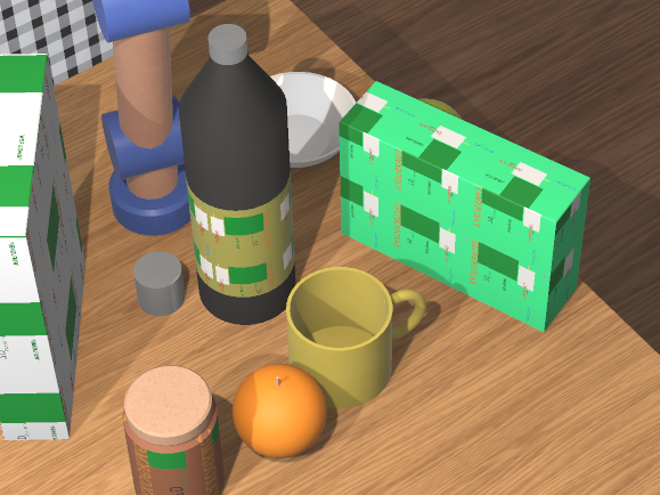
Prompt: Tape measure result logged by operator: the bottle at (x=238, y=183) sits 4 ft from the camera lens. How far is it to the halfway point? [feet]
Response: That comes to 2 ft.

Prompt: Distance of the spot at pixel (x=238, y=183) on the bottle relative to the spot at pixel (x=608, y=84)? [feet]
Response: 4.1 ft

